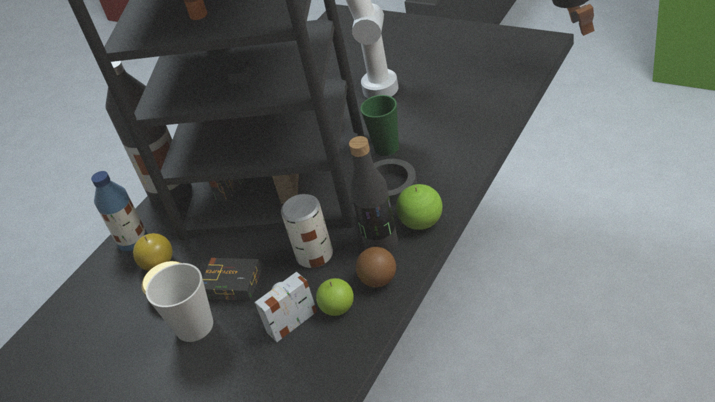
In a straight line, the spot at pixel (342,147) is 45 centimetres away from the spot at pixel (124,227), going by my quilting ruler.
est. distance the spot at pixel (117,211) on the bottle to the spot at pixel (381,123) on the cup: 51 centimetres
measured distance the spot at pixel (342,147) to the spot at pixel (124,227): 45 centimetres
